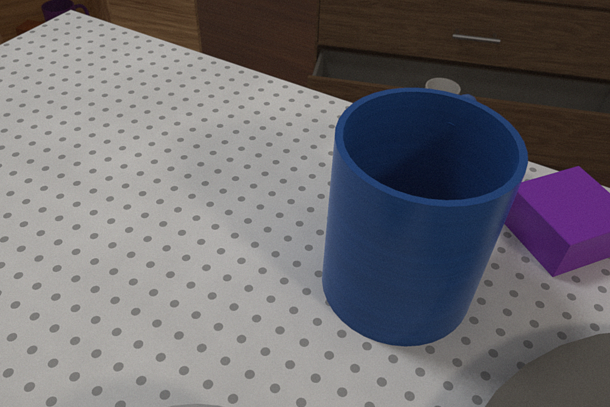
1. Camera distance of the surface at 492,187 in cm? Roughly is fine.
Approximately 22 centimetres.
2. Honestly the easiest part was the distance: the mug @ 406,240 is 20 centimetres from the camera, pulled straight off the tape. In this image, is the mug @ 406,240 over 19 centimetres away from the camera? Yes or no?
Yes.
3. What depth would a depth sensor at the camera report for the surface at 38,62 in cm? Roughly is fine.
That's 41 centimetres.
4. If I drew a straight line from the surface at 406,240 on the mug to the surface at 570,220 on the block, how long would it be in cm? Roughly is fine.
Straight line: 12 centimetres.
